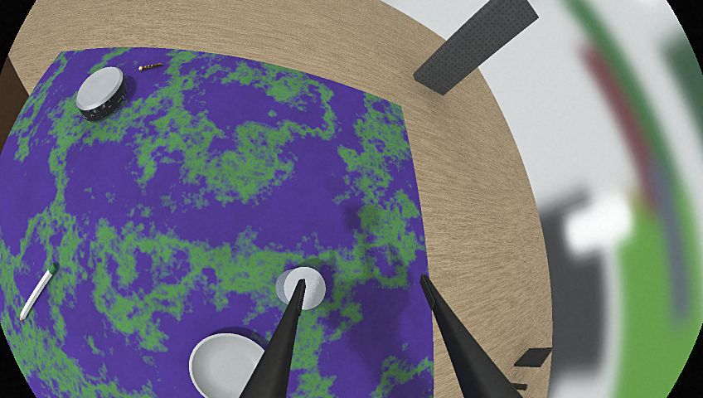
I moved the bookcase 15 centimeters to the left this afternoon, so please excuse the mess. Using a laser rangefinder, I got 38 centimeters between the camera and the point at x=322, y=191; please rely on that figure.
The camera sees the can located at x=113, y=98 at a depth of 21 centimeters.
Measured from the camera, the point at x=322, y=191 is 38 centimeters away.
